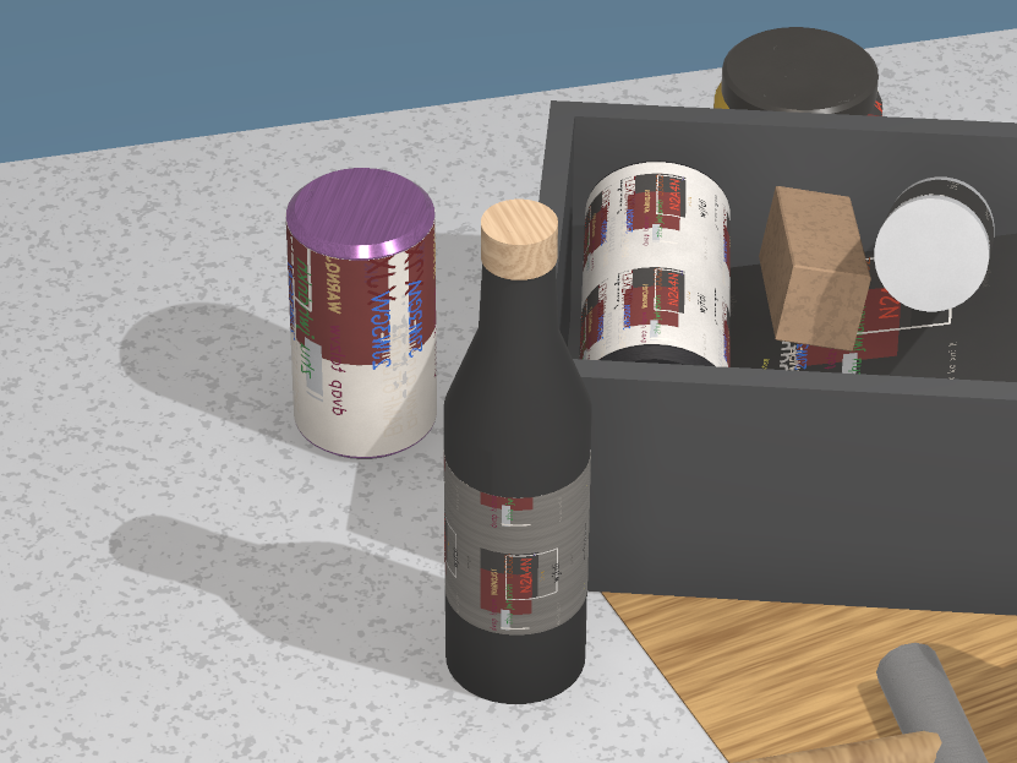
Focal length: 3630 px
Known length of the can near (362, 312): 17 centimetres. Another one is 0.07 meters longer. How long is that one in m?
0.24
